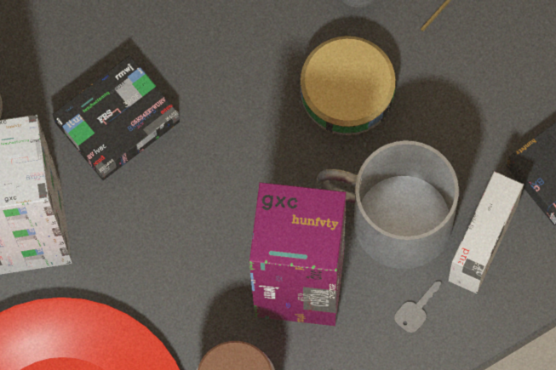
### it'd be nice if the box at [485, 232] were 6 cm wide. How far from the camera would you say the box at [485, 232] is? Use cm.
around 223 cm

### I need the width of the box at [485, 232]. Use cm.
around 3 cm

